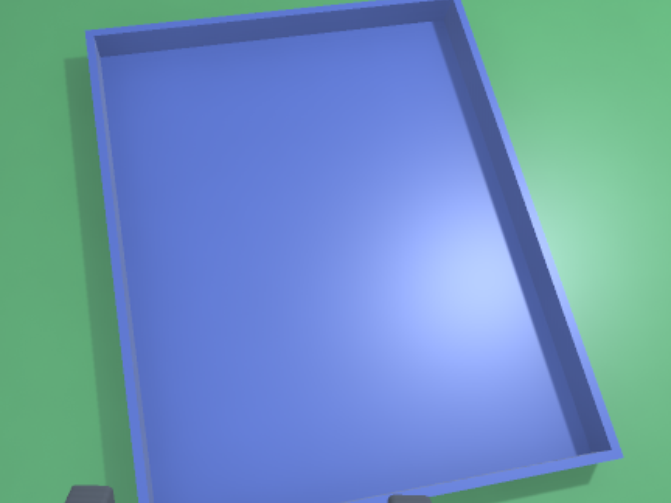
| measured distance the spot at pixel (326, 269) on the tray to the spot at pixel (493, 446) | 4.5 in. |
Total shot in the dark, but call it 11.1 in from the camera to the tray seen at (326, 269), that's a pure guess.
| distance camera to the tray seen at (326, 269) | 11.6 in. |
